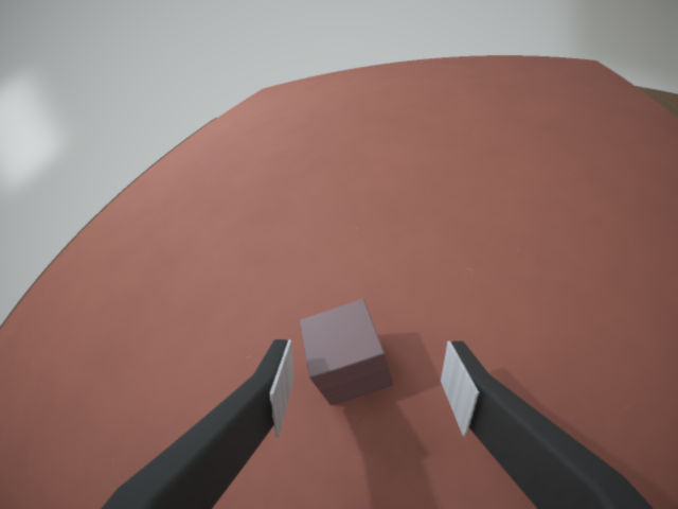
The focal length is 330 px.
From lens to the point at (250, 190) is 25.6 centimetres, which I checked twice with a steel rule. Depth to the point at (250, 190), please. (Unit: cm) The depth is 25.6 centimetres.
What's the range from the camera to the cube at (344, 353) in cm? That's 9.6 centimetres.
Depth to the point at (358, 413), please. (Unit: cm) It's 10.4 centimetres away.
